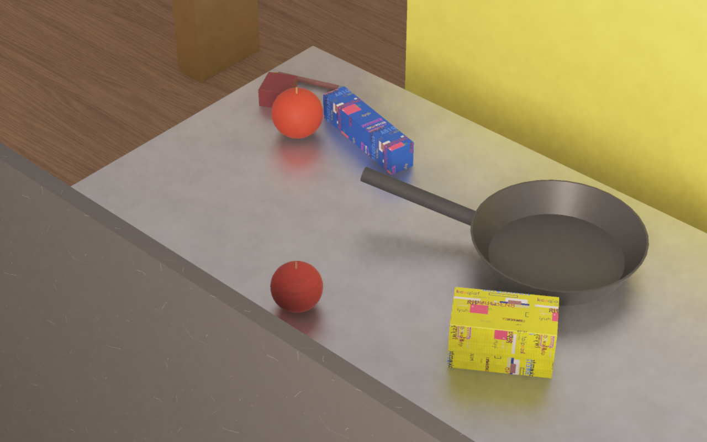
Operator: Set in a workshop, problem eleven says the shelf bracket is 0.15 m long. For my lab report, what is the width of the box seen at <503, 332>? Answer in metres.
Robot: Approximately 0.13 m
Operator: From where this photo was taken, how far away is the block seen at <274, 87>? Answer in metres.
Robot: Approximately 2.12 m
